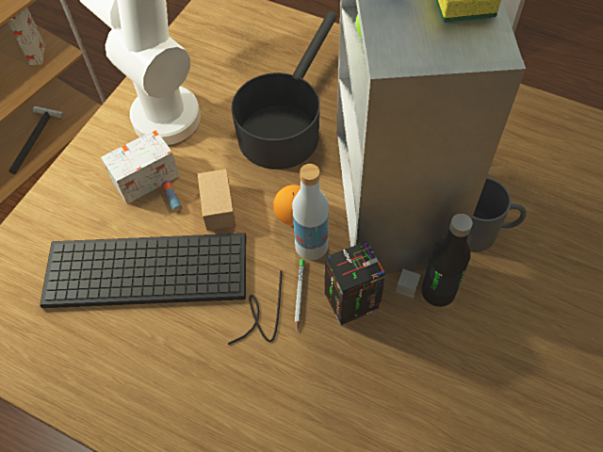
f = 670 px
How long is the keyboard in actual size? approx. 35.7 centimeters
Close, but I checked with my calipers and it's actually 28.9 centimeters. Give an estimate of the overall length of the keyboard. 28.9 centimeters
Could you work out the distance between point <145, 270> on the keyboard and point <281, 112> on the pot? approx. 35.7 centimeters
